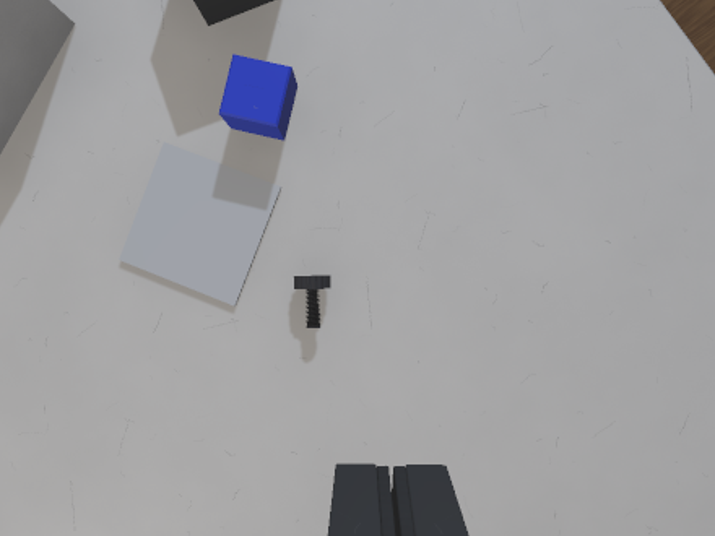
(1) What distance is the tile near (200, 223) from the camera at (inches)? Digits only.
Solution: 12
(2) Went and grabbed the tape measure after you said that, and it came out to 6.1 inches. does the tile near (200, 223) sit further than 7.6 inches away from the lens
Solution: No.
